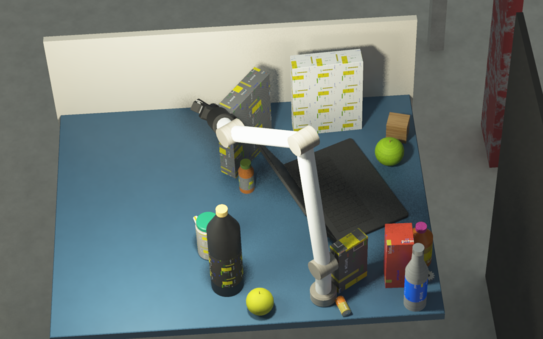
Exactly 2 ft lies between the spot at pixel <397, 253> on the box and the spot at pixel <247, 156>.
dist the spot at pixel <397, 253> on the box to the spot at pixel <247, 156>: 2 ft.
